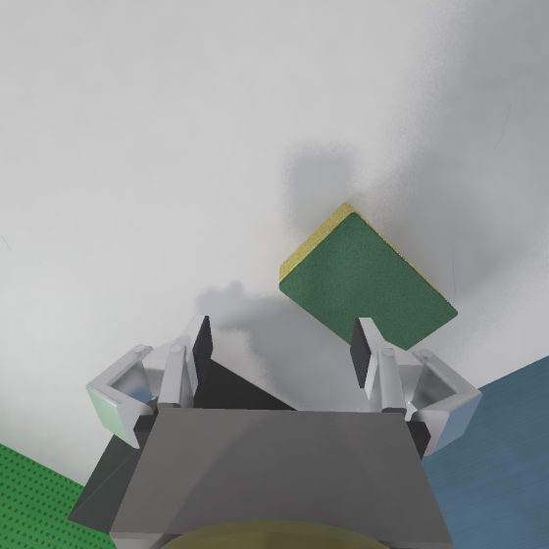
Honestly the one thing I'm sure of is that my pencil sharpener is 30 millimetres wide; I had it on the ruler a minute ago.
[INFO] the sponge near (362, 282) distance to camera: 190 millimetres
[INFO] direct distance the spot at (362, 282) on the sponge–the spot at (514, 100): 133 millimetres
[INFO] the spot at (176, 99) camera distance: 174 millimetres
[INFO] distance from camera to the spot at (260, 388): 278 millimetres
